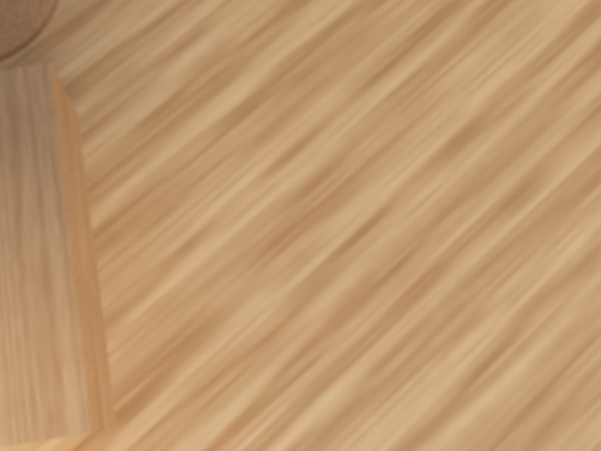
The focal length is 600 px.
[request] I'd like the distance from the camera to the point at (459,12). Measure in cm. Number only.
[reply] 31.2
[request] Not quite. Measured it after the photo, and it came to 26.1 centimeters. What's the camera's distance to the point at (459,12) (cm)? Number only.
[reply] 26.1
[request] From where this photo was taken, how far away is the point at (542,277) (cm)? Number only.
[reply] 23.3
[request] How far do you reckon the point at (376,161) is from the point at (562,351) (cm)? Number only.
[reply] 9.7
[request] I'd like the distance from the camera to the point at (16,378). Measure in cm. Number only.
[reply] 16.7
